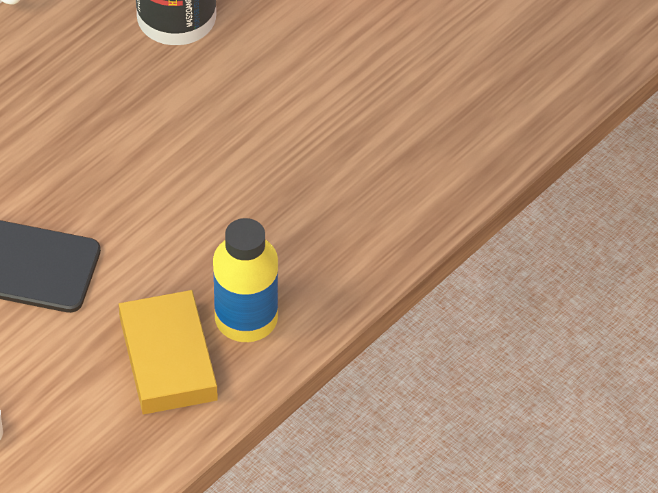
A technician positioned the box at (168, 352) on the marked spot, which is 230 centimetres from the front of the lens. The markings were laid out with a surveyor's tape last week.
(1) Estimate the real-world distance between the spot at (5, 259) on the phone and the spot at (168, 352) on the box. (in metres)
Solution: About 0.16 meters
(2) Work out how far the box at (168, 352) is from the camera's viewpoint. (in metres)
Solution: 2.3 meters
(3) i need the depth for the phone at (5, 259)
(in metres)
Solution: About 2.37 meters
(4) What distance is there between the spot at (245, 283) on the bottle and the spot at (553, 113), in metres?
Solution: About 0.35 meters
